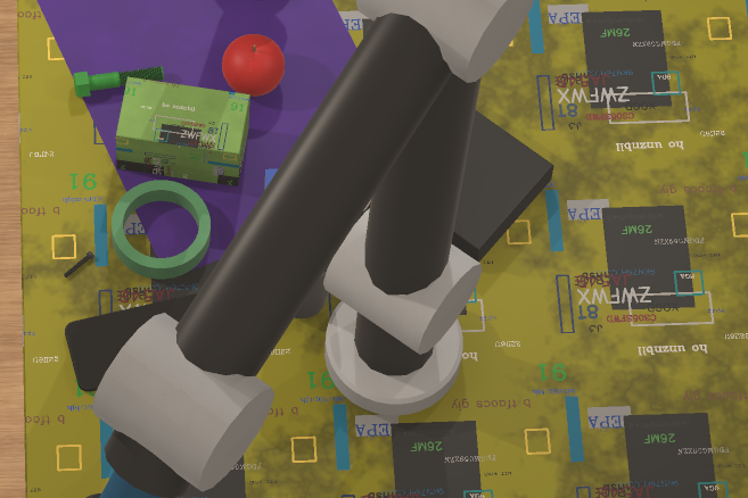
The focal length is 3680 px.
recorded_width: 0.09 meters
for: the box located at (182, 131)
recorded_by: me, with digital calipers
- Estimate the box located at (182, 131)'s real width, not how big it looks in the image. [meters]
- 0.09 meters
